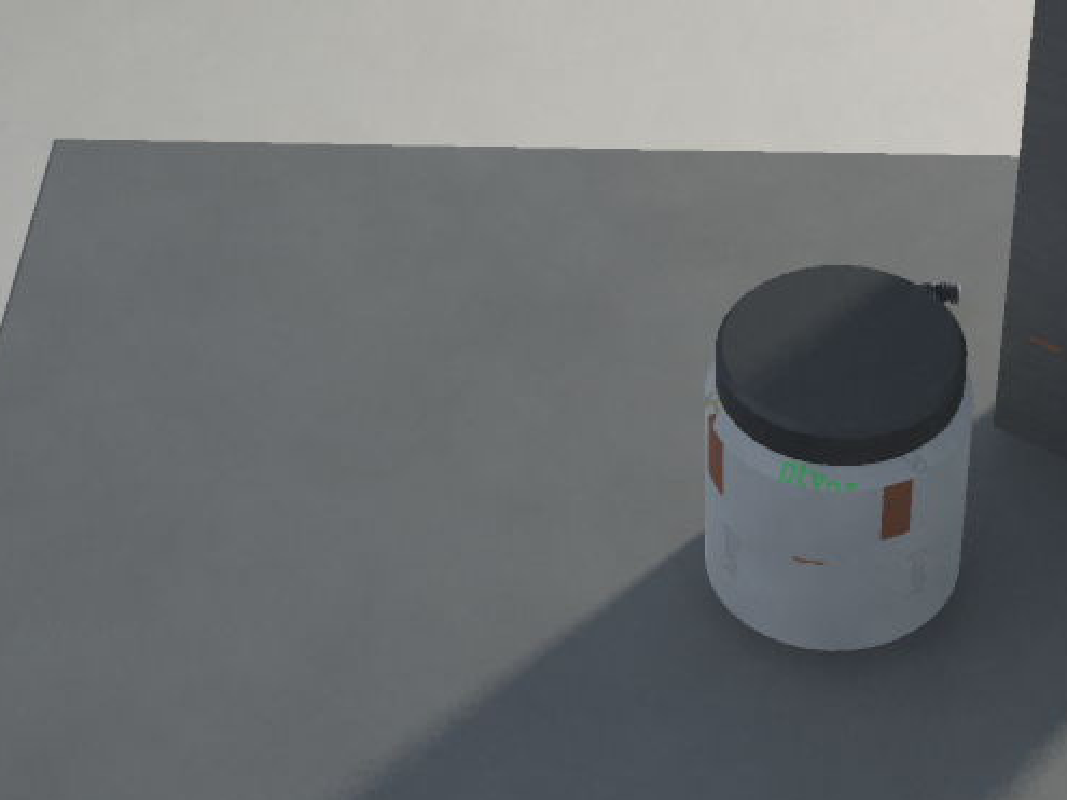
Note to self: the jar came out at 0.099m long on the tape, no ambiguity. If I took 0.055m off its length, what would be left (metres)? 0.044m
